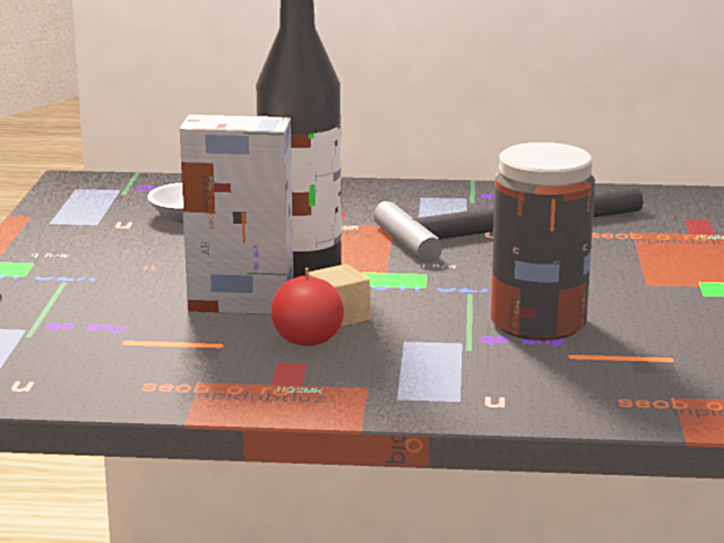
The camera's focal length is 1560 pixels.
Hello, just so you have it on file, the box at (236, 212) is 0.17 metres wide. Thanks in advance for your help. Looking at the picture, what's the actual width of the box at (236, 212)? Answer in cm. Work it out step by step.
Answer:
Actual span ≈ 17.0 cm (as stated)
Answer: 17.0 cm
